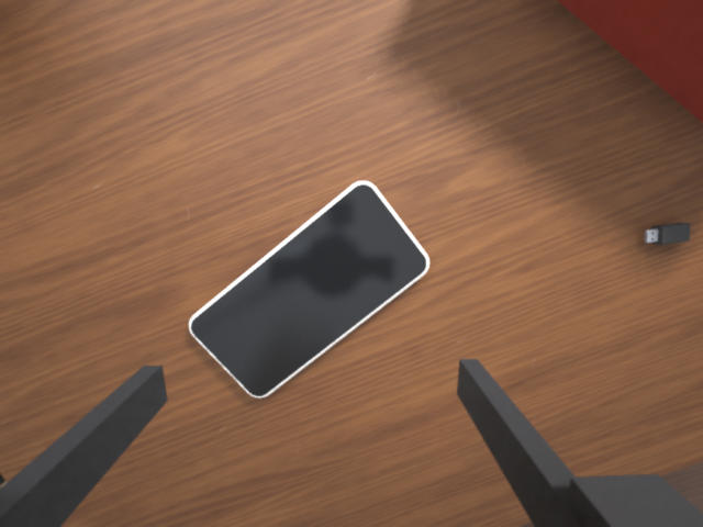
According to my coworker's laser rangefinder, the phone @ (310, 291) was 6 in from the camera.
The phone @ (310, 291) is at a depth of 6 in.
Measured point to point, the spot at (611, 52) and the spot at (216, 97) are 8 in apart.
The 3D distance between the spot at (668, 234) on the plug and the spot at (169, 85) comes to 10 in.
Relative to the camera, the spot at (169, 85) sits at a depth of 6 in.
